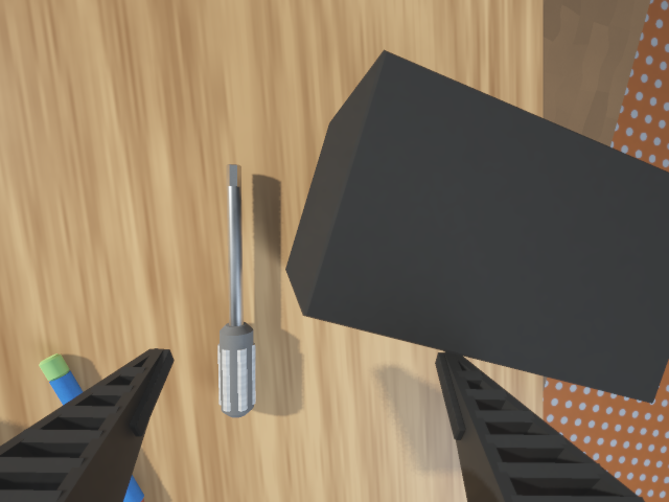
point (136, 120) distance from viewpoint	17 cm.
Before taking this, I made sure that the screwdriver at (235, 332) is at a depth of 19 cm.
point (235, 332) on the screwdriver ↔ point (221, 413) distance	6 cm.
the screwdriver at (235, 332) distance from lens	19 cm.
